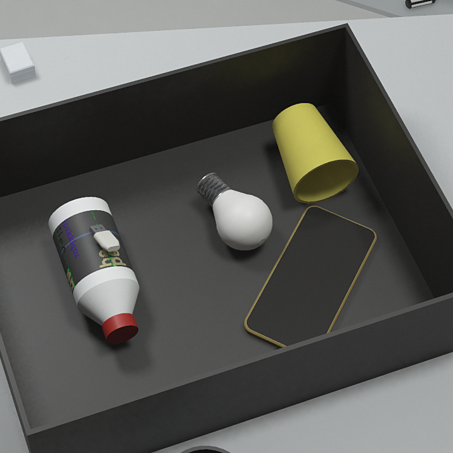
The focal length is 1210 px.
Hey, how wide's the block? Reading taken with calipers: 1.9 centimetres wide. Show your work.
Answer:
Actual size = 1.9 cm (your figure)
So the width is 1.9 cm.
